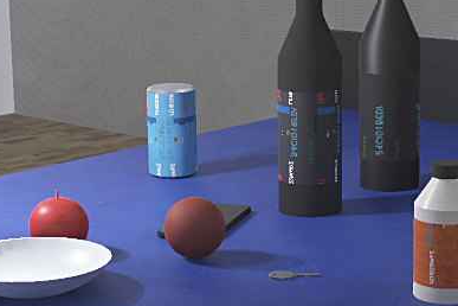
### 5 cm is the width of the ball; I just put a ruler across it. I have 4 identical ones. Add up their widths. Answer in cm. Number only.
20

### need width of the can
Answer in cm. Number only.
5

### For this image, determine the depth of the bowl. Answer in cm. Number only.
123

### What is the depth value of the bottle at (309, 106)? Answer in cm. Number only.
135

